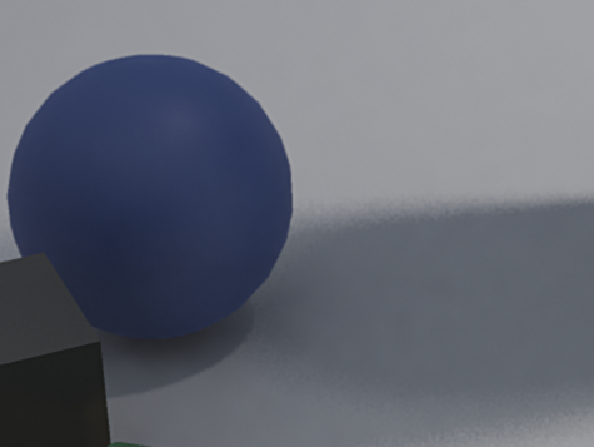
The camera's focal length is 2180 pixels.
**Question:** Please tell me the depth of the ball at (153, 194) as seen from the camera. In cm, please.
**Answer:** 48.1 cm

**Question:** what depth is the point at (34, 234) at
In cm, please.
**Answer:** 49.4 cm

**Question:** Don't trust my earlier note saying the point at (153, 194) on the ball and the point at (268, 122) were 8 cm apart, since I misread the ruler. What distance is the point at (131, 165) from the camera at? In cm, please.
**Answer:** 48.1 cm

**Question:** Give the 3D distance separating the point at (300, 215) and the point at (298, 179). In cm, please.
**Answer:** 2.2 cm

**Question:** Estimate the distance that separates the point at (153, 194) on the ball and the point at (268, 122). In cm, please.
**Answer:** 4 cm

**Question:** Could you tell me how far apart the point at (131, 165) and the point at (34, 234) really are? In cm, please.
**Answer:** 3 cm

